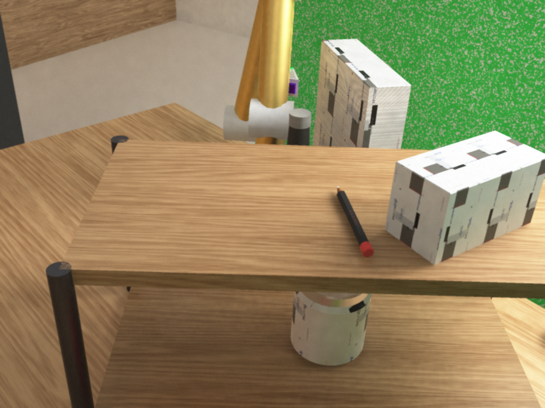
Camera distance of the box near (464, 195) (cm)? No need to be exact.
53 centimeters, roughly.
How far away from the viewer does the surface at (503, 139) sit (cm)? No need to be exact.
Estimated at 61 centimeters.
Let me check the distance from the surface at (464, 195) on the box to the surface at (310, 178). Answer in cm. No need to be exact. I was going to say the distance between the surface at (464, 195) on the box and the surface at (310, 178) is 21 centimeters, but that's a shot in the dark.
Straight line: 20 centimeters.
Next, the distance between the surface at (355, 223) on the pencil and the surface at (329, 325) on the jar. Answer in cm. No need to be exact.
That's roughly 16 centimeters.
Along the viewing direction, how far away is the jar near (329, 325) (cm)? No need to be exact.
The depth is 70 centimeters.
